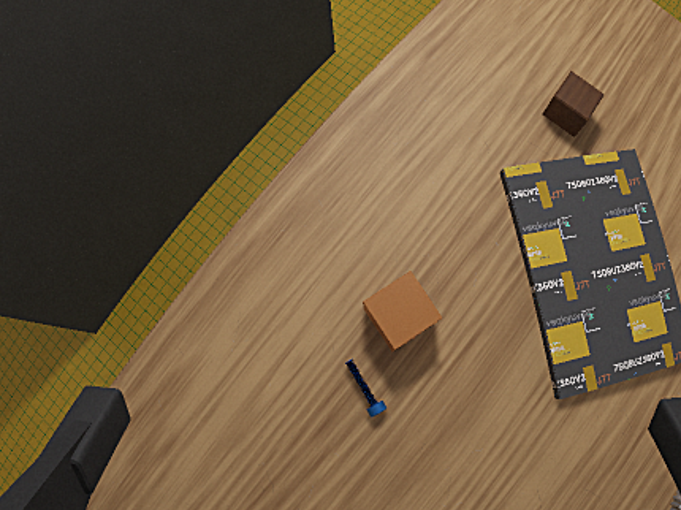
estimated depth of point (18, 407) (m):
1.05
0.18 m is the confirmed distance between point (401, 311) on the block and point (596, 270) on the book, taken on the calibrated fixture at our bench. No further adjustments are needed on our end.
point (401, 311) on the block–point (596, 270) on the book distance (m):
0.18
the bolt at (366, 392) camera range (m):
0.41
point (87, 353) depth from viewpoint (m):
1.08
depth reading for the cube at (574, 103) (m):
0.43
